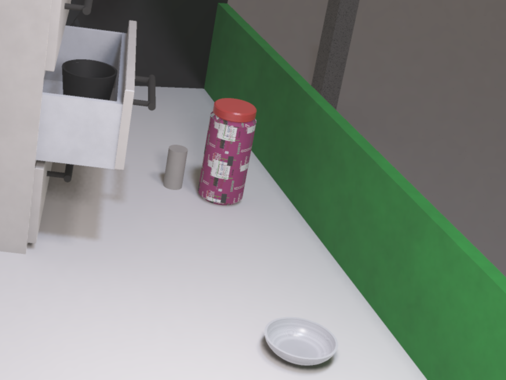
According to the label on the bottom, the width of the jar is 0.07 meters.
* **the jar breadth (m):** 0.07
